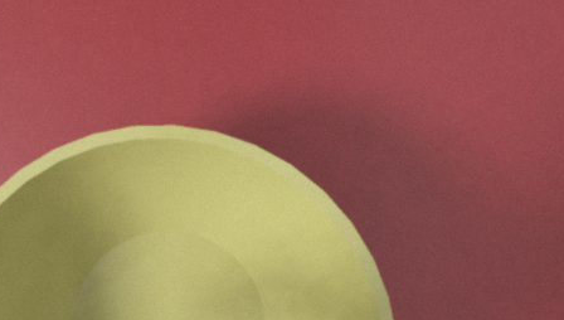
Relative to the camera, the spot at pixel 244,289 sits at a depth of 6.3in.
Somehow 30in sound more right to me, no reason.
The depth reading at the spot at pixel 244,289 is 6.3in.
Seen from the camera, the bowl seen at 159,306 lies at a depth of 6.1in.
